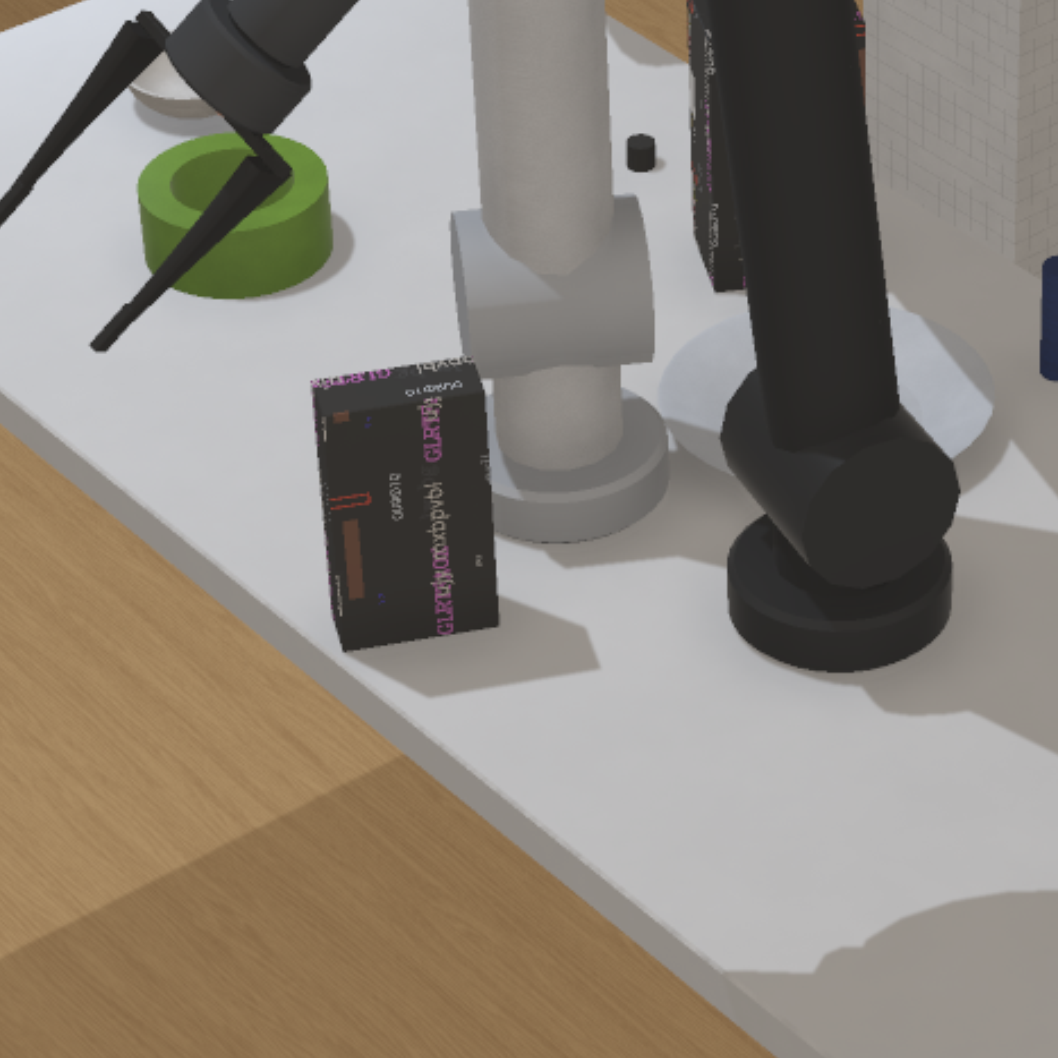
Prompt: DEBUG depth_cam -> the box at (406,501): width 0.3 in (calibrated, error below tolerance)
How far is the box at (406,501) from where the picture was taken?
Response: About 7.8 feet.

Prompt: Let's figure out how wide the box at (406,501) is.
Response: 0.3 in can't be right. It looks like about 0.3 feet.

